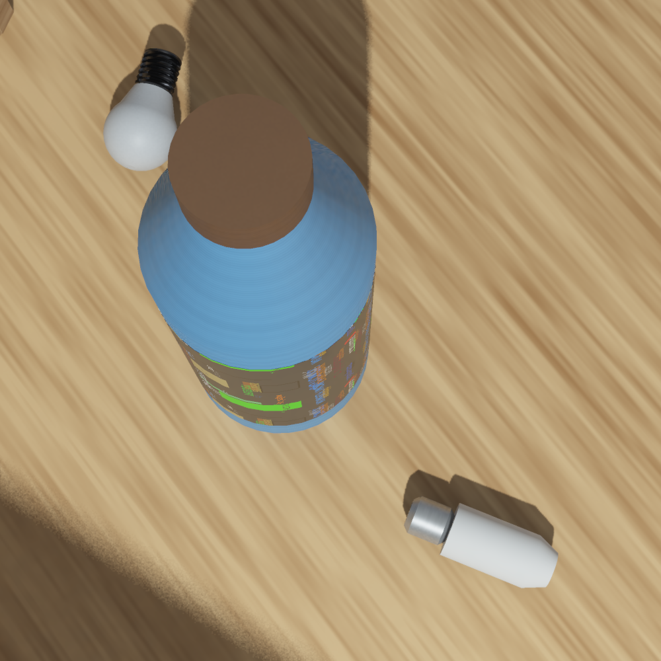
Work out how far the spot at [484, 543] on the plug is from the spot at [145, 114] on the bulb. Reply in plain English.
The distance from the spot at [484, 543] on the plug to the spot at [145, 114] on the bulb is 179 mm.
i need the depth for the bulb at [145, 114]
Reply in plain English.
Measured from the camera, the bulb at [145, 114] is 407 mm away.
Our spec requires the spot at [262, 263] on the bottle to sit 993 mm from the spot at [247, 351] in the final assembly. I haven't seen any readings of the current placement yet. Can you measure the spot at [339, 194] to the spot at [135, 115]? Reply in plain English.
The Euclidean distance from the spot at [339, 194] to the spot at [135, 115] measures 145 mm.
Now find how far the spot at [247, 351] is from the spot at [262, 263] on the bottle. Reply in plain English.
The vector from the spot at [262, 263] on the bottle to the spot at [247, 351] has a length of 30 mm.
